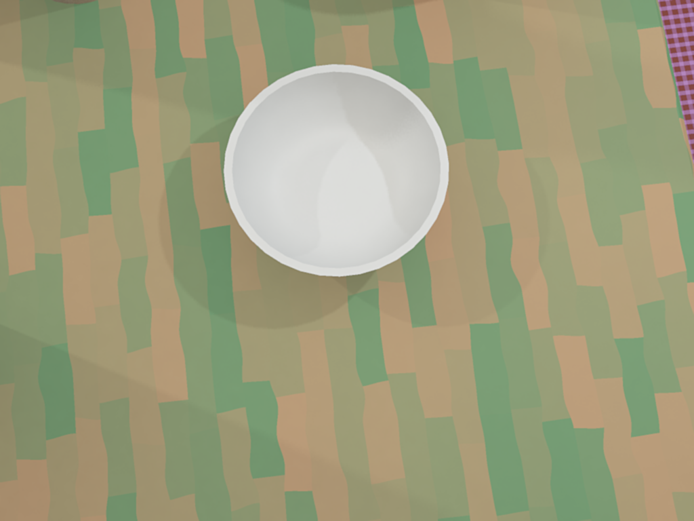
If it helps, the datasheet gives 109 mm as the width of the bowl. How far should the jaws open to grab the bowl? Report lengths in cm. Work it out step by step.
Actual span = 10.9 cm, as given
There's nothing to calculate: the width is 10.9 cm.
